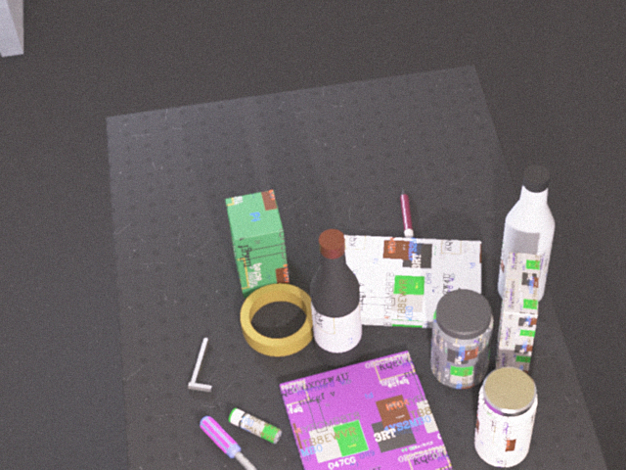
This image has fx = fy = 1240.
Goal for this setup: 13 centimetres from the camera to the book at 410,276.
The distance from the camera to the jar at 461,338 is 146 centimetres.
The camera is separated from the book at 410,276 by 165 centimetres.
